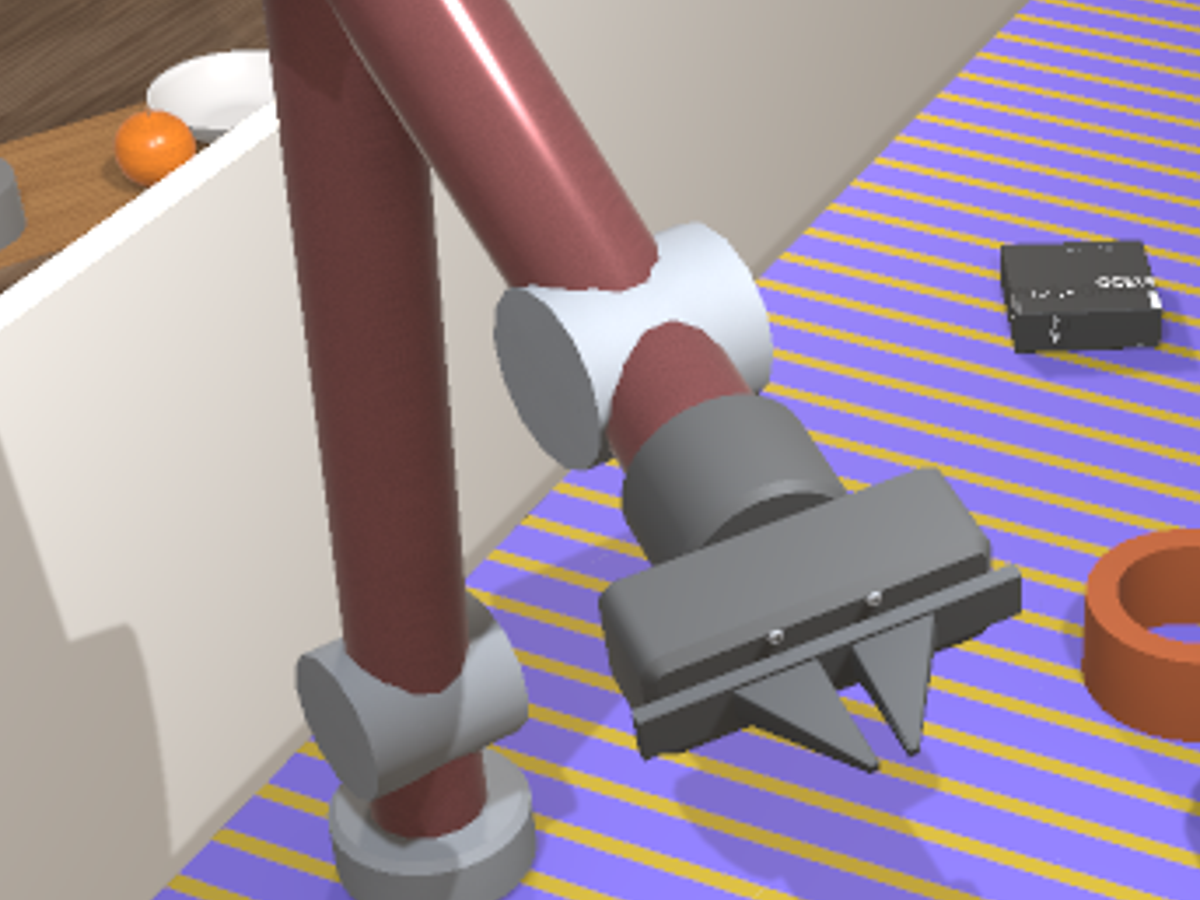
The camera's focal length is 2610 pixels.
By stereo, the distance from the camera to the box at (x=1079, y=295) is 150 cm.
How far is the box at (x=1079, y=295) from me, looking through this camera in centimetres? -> 150 cm
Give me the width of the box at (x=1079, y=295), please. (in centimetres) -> 9 cm
